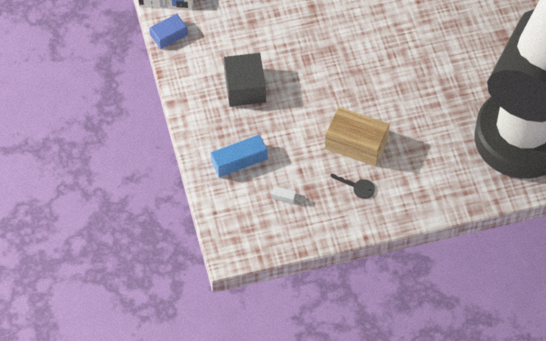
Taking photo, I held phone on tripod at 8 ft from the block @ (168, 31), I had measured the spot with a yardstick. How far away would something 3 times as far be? 24 ft
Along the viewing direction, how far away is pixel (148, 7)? Around 8 ft
